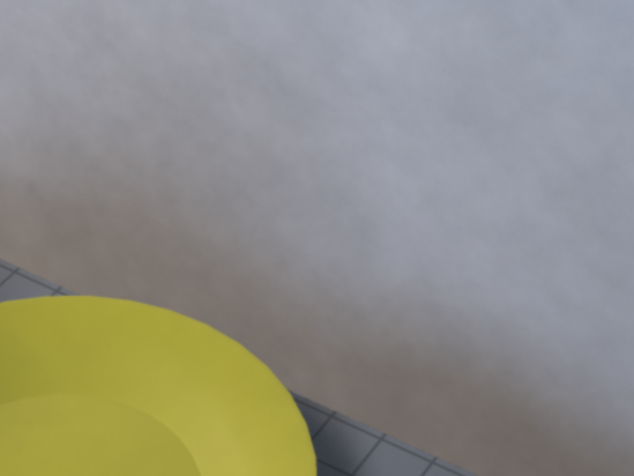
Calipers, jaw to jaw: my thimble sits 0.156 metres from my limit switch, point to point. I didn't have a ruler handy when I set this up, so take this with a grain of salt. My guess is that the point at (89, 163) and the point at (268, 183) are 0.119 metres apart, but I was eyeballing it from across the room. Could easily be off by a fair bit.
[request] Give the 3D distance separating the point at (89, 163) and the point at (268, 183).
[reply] about 0.149 metres
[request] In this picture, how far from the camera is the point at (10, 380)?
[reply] about 0.889 metres
